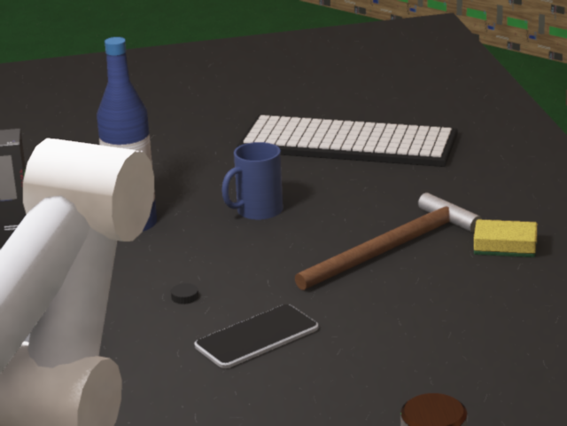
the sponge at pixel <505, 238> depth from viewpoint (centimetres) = 219
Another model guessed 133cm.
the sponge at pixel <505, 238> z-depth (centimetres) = 219
